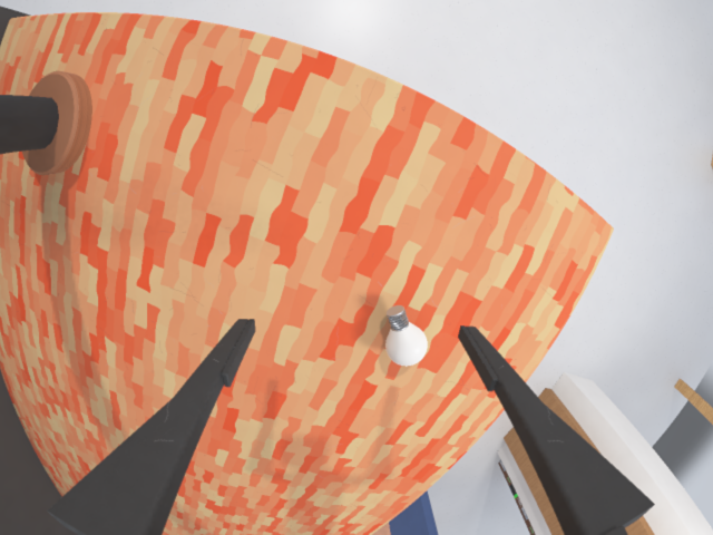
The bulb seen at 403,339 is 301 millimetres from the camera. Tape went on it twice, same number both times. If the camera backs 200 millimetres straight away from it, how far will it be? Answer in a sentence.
That would be 501 millimetres.
